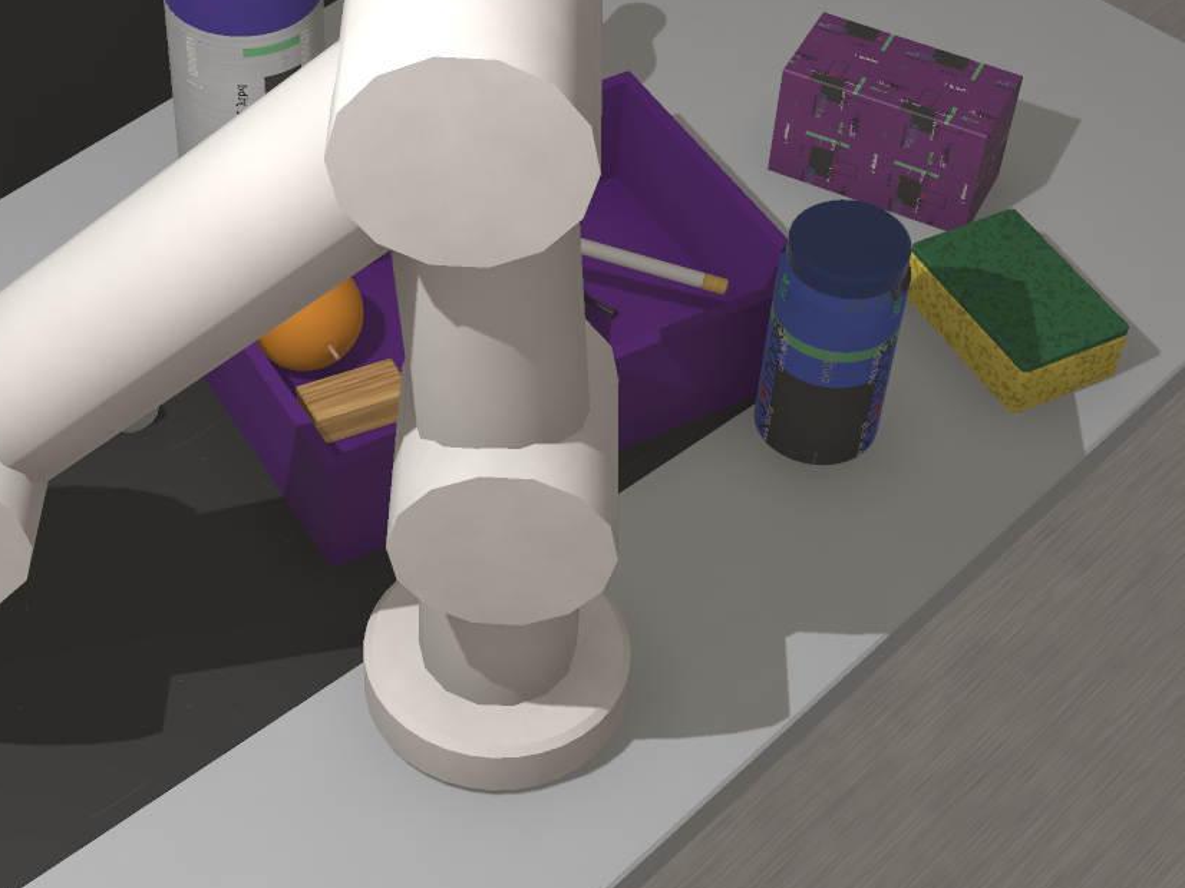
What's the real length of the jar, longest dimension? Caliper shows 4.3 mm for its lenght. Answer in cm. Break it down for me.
4.3 mm can't be right, so I'll go by the picture.
Distance ≈ 123.6 cm
Edges: (812, 464), (856, 201)
Apparent span = √((856 − 812)² + (464 − 201)²) = 267 px
Focal length ≈ 2340 px
True span = distance × apparent span / focal length = 123.6 × 267 / 2340 = 14.1 cm
